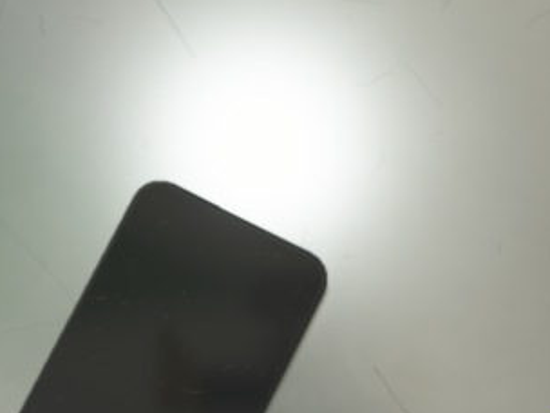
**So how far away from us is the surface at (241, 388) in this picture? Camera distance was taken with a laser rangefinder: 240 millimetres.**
240 millimetres

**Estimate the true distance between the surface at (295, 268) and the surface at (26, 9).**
146 millimetres

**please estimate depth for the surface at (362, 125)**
260 millimetres

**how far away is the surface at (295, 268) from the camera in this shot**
245 millimetres

